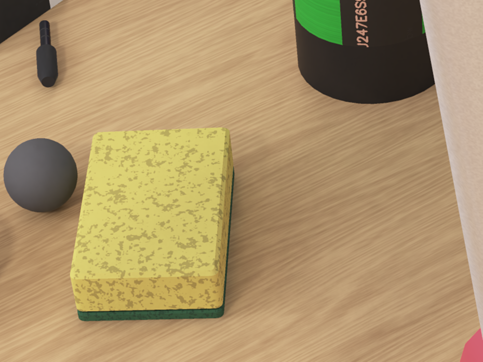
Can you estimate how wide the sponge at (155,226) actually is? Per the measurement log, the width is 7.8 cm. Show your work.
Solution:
Physical size ≈ 7.8 cm, as given
No estimate is needed, so the answer is 7.8 cm.
